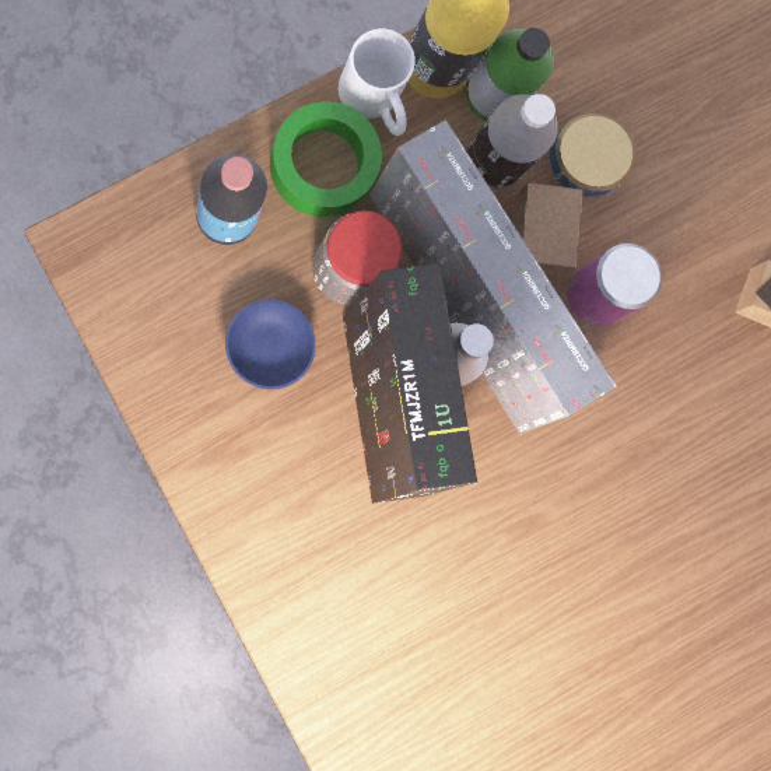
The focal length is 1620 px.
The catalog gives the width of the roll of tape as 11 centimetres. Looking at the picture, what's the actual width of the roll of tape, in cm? 11 centimetres
